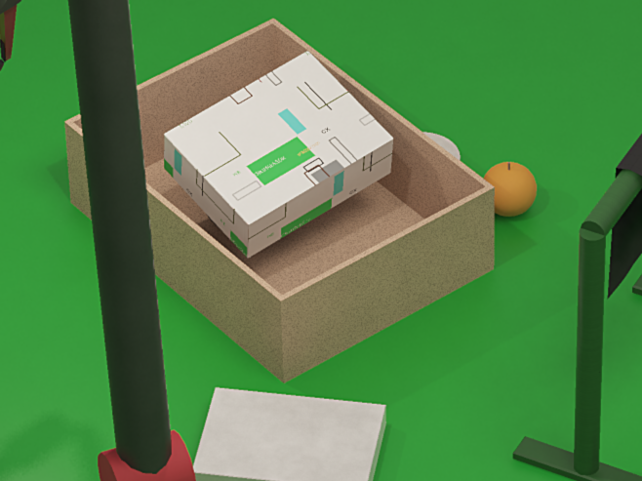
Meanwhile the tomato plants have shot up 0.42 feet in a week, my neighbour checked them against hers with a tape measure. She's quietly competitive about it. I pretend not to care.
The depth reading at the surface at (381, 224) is 16 feet.
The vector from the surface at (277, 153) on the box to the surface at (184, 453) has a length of 1.8 feet.
